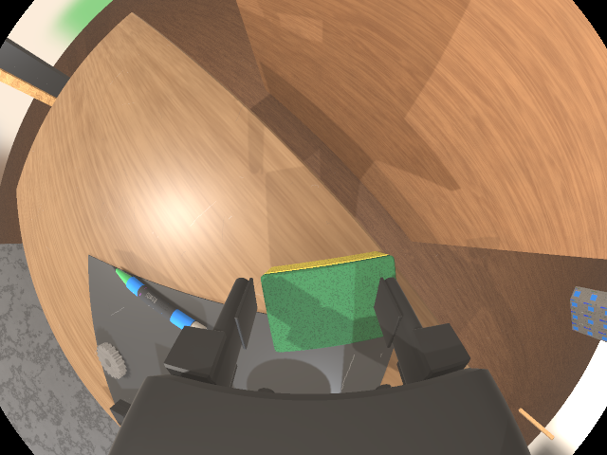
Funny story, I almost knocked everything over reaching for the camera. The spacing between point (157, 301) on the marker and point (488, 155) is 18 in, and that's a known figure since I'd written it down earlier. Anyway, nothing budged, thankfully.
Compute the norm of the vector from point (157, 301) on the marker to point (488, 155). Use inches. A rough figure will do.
18 in
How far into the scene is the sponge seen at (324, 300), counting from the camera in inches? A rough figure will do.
approximately 5 in
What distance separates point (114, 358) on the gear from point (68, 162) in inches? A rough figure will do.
approximately 12 in
